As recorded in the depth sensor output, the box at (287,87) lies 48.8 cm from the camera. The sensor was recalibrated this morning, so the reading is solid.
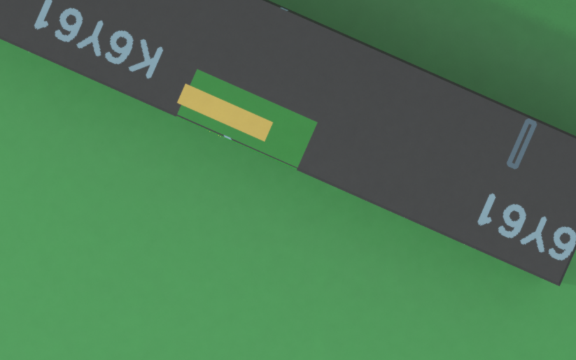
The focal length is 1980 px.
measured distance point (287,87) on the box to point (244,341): 7.4 cm
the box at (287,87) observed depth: 48.8 cm
